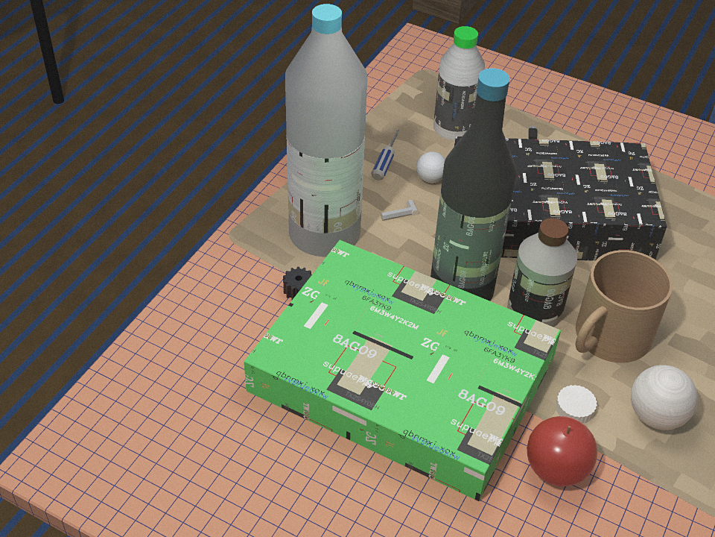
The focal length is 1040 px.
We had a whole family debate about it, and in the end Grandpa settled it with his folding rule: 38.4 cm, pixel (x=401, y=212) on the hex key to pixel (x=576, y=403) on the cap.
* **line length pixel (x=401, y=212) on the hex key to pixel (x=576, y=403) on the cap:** 38.4 cm
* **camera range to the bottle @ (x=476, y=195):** 120.1 cm
